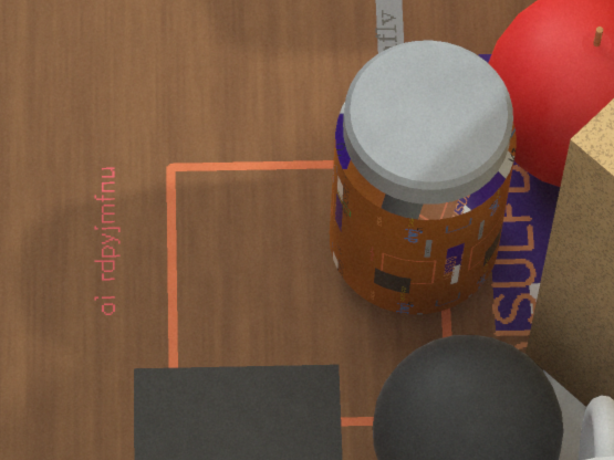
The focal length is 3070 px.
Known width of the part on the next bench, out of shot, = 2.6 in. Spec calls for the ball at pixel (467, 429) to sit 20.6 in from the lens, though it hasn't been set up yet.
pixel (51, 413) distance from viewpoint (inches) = 43.7
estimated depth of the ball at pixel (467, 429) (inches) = 41
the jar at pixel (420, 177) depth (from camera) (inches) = 40.8
